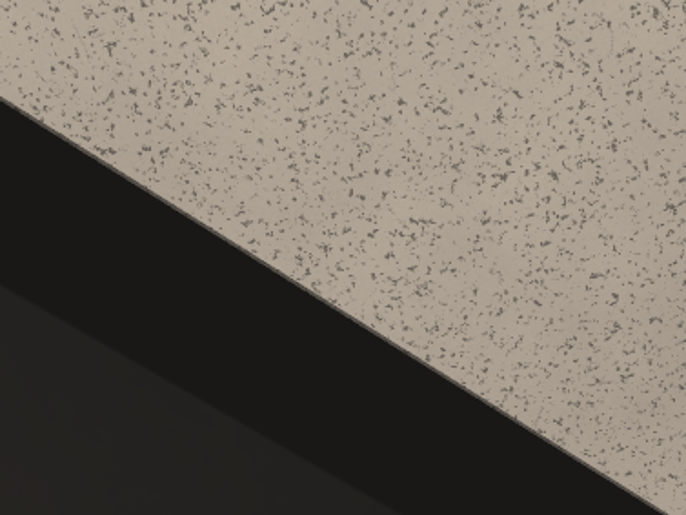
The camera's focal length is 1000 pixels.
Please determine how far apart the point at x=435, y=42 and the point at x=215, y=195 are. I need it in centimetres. approx 5.5 centimetres
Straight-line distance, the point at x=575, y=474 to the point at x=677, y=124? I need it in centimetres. Roughly 67.4 centimetres.
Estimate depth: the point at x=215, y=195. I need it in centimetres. Around 20.5 centimetres.
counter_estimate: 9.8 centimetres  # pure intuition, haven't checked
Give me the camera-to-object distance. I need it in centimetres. It's 20.5 centimetres away.
